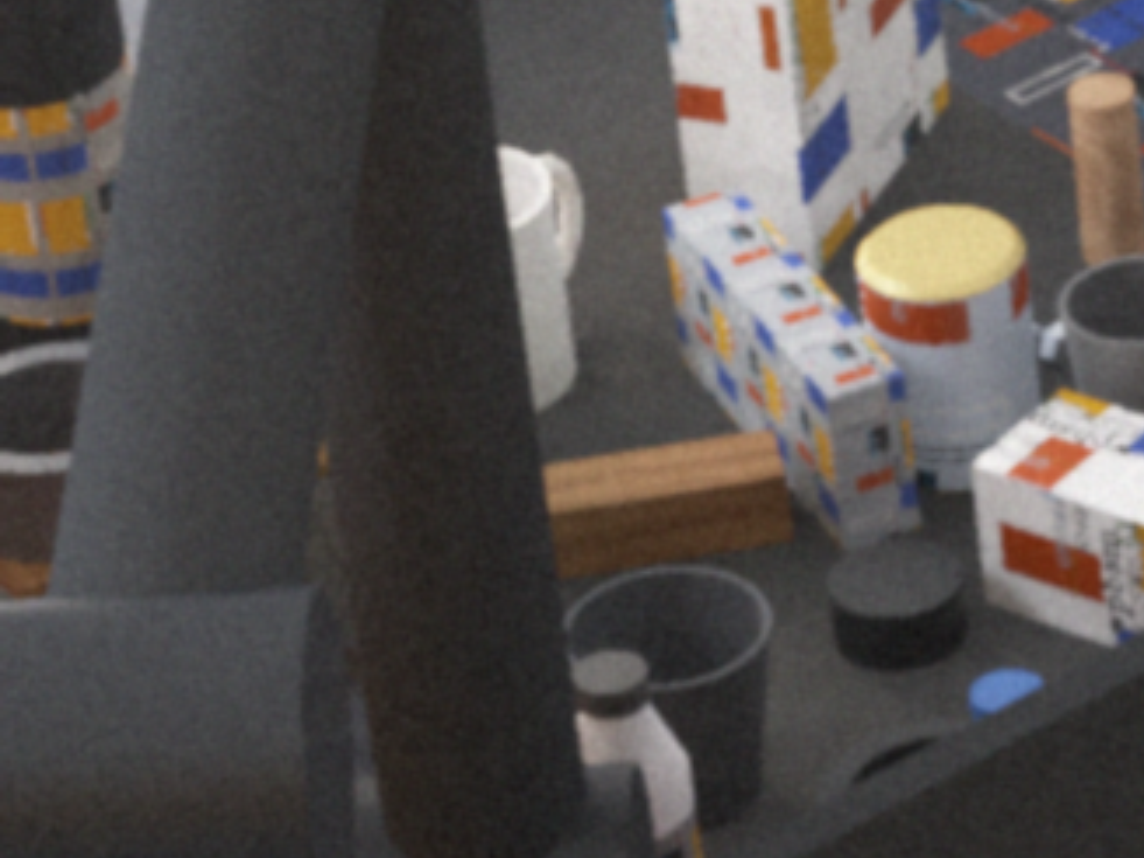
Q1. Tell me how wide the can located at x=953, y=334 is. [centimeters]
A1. 7 cm

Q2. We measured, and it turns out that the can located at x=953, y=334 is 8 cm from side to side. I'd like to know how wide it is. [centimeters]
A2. 8 cm

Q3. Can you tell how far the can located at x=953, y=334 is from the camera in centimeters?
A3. 451 cm

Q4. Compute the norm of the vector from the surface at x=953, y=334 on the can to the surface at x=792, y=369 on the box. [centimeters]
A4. 9 cm

